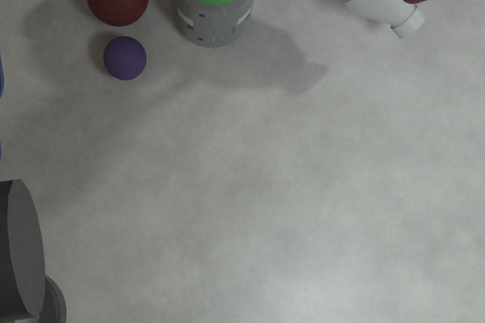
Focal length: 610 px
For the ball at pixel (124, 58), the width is 4.1 centimeters.
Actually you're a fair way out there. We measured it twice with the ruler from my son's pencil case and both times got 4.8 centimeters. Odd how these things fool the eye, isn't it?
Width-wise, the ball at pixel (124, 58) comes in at 4.8 centimeters.
